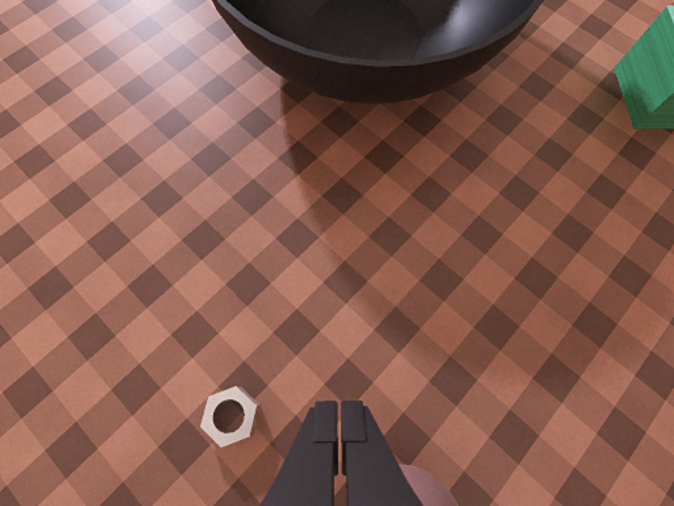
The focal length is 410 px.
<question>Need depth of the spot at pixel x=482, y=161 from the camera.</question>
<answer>about 8.2 inches</answer>
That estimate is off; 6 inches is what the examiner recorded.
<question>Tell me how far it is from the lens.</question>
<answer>6 inches</answer>
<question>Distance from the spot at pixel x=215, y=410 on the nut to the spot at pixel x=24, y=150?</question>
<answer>about 4.8 inches</answer>
